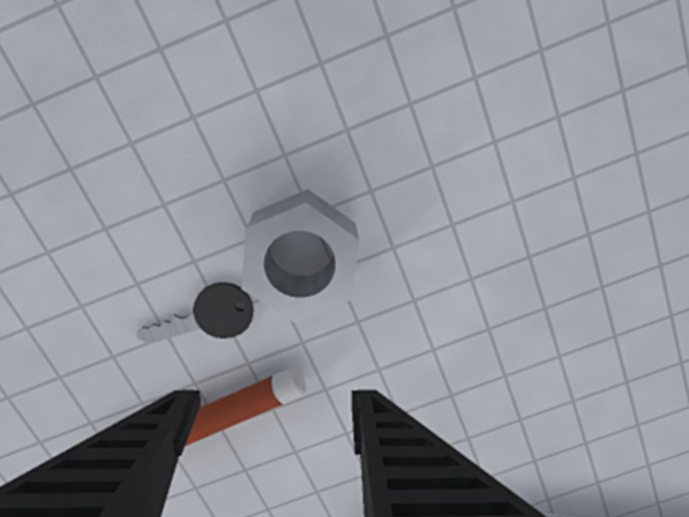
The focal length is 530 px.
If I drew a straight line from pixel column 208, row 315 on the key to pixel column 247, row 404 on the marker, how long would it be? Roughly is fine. ~4 centimeters
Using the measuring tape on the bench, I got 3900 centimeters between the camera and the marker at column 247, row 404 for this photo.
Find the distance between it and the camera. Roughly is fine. About 21 centimeters, going by the photo. Is 3900 centimeters a typo?
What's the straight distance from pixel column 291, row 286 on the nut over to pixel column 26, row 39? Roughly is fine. ~12 centimeters
